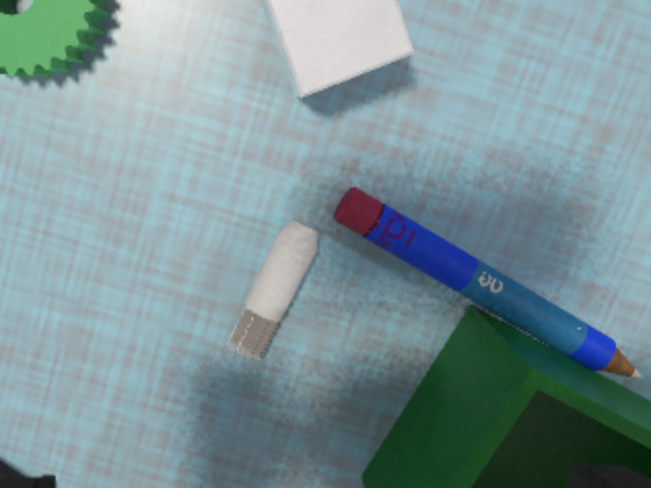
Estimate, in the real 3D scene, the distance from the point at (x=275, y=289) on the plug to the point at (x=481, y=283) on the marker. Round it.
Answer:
around 0.07 metres
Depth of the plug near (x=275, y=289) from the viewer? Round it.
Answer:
around 0.23 metres
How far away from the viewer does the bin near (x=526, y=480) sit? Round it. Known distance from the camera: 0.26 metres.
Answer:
0.26 metres
